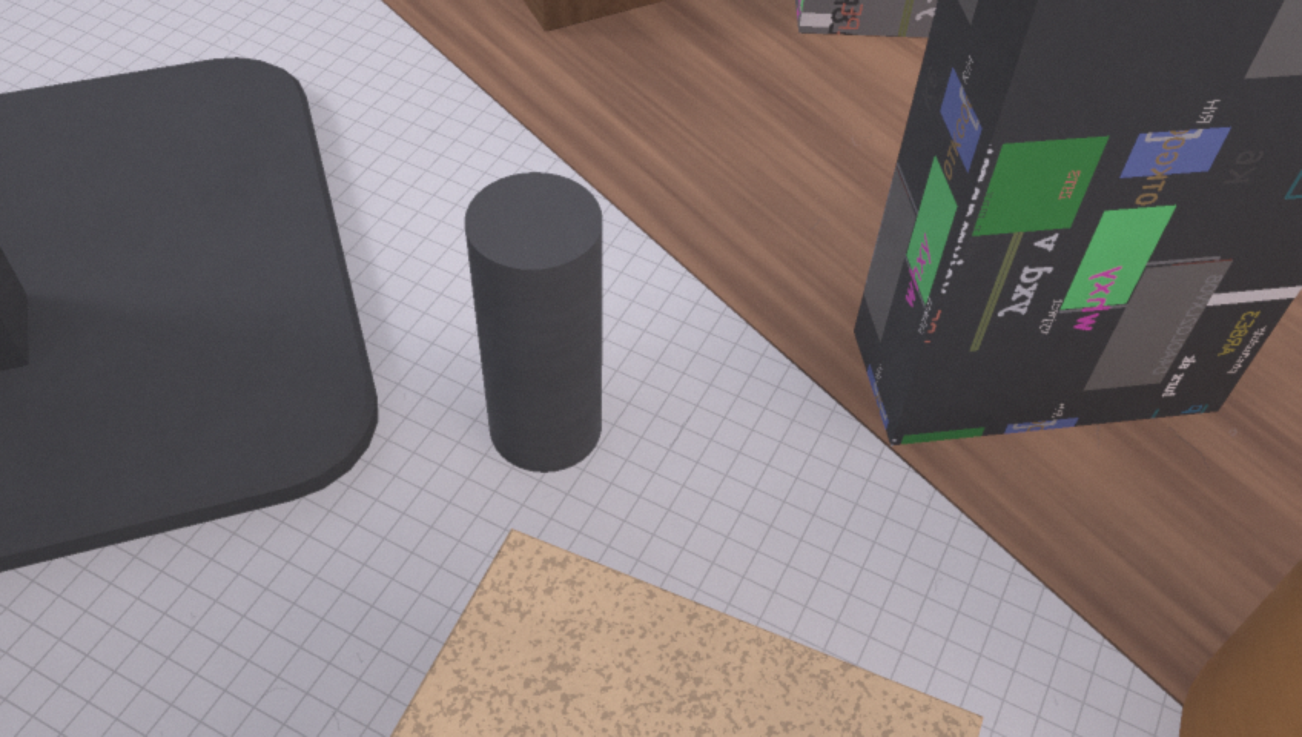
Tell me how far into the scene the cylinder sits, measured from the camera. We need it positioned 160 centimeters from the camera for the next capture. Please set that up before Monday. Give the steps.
Real size ≈ 2.8 cm
Opposite edges: (476, 322), (601, 322)
Size in the image = 601 - 476 = 125 px
Focal length ≈ 1210 px
Distance from the camera = focal length * real size / size in the image = 1210 * 2.8 / 125 = 27.1 cm
